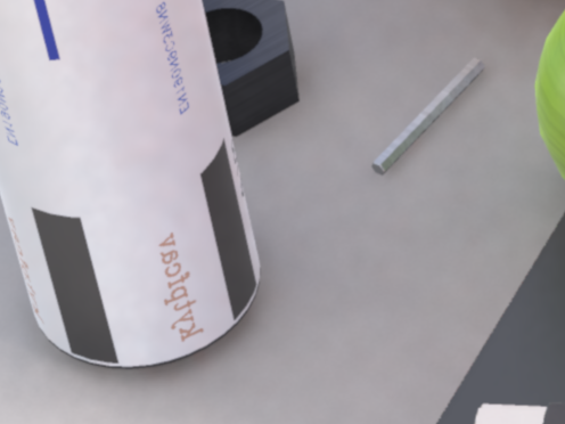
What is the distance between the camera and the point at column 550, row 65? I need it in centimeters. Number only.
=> 84.1
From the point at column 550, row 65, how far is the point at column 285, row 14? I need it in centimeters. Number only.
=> 9.3
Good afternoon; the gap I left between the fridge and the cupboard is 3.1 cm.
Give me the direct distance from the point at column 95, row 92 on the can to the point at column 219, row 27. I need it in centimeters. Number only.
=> 13.1
